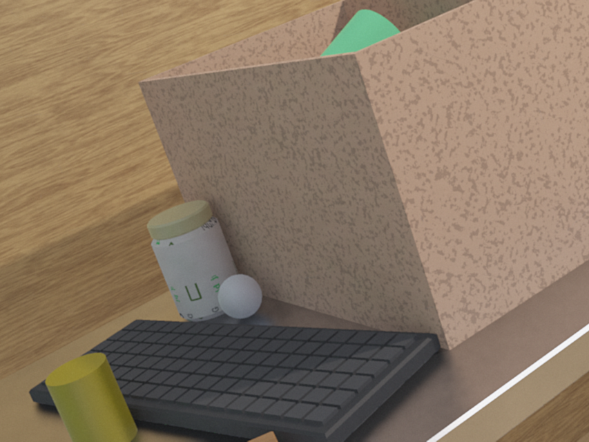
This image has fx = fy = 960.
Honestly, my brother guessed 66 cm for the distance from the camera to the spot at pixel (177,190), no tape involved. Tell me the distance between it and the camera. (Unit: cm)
127 centimetres

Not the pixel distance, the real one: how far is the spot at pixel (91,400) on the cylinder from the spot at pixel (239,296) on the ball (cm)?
19.7 centimetres

